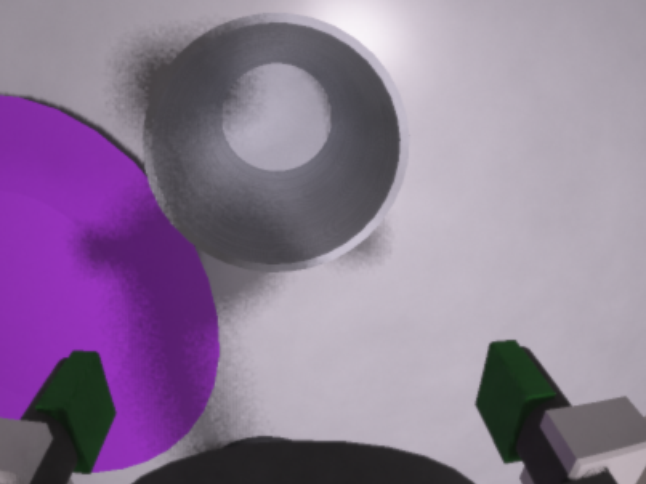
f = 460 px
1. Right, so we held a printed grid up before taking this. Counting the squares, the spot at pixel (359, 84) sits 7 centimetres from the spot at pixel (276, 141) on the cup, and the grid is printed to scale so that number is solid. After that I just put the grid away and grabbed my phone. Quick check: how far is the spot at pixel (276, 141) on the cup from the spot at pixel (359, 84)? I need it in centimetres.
7 centimetres
